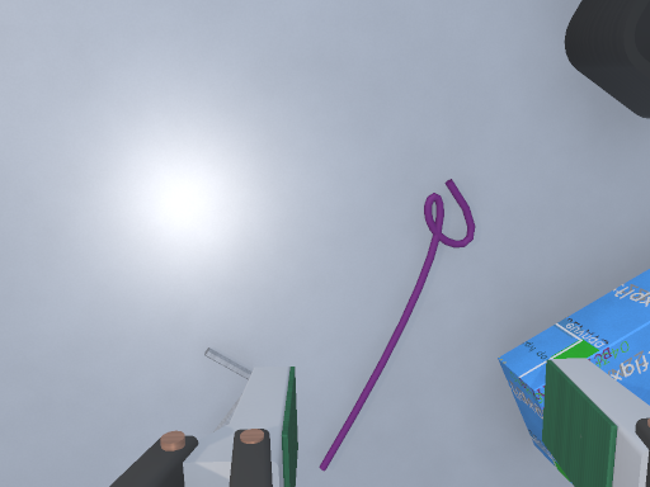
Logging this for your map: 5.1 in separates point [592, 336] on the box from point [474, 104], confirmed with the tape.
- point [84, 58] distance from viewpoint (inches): 8.3
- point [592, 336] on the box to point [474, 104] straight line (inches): 5.1
